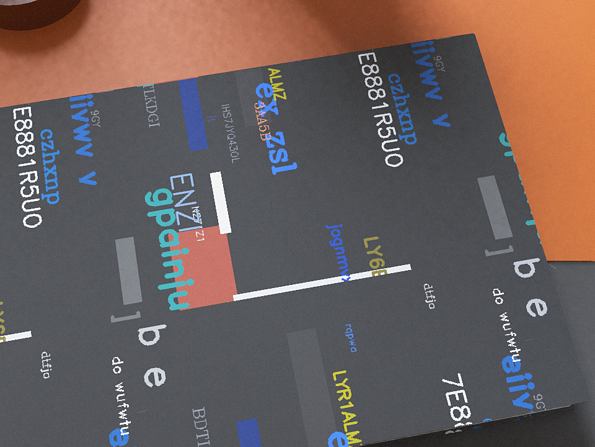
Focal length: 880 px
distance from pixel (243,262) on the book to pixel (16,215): 3.5 inches
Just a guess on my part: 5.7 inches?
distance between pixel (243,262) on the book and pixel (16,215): 3.5 inches
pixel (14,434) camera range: 12.1 inches
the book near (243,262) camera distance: 13.2 inches
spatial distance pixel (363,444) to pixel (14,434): 4.8 inches
